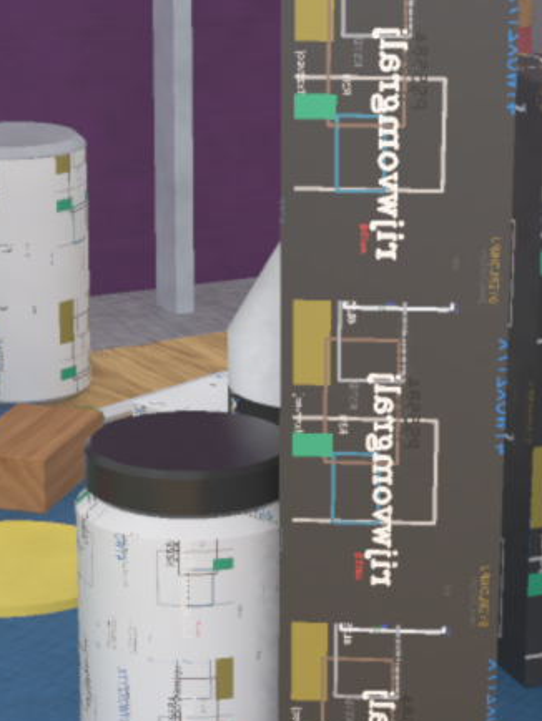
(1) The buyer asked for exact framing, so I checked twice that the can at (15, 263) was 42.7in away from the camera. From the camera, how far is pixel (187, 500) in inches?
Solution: about 27.8in
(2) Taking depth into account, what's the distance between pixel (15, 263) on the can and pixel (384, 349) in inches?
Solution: about 20.8in
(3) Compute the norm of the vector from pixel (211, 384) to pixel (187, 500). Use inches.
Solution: about 12.6in
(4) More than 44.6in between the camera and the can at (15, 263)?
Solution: no
